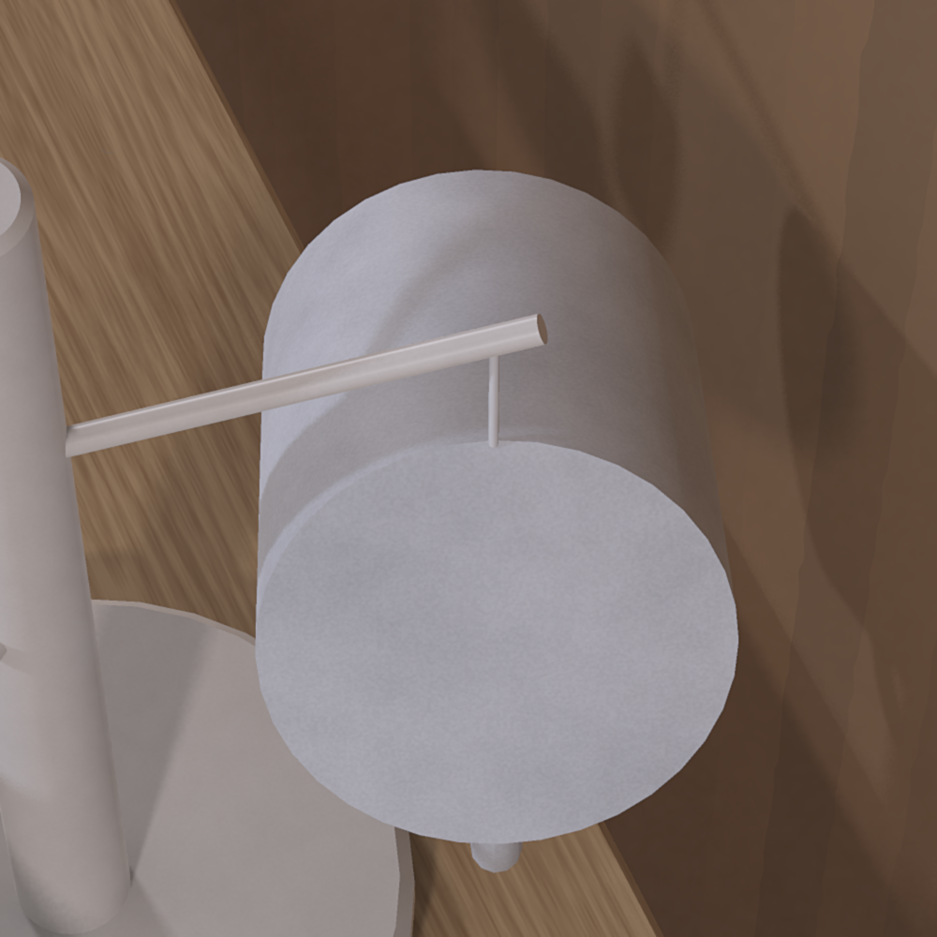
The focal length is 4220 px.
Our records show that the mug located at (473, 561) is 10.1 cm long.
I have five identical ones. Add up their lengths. It works out to 50.5 cm.
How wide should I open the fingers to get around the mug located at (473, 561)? 6.4 cm
